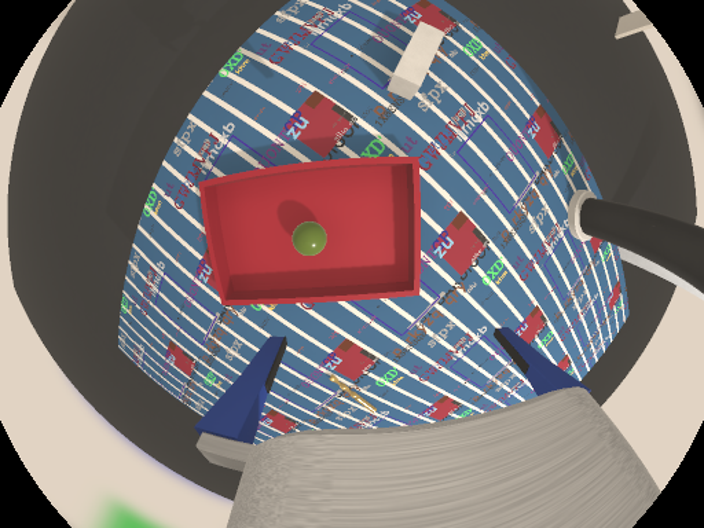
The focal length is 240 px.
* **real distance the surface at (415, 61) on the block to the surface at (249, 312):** 390 millimeters
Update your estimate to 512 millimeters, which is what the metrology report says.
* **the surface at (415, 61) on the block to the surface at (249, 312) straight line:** 512 millimeters
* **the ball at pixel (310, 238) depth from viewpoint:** 330 millimeters
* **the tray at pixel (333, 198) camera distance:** 363 millimeters
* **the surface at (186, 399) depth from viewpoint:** 526 millimeters
